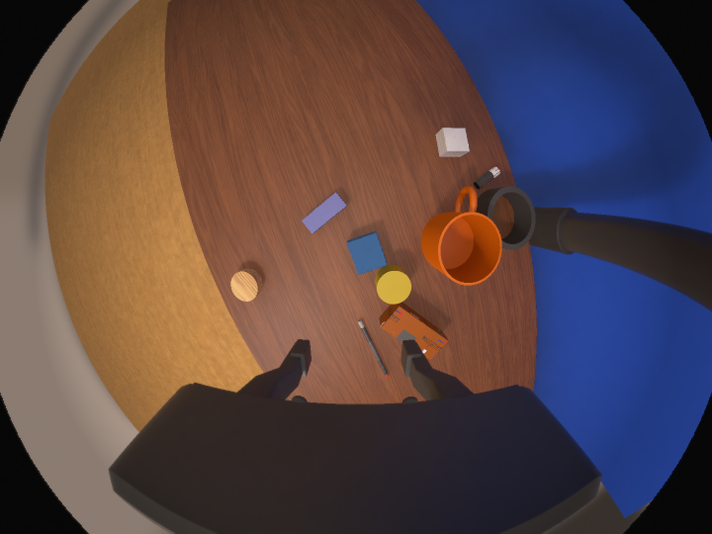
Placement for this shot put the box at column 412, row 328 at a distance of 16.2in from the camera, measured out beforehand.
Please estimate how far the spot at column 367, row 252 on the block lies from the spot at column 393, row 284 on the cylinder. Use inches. 2.7in
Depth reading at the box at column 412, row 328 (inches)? 16.2in
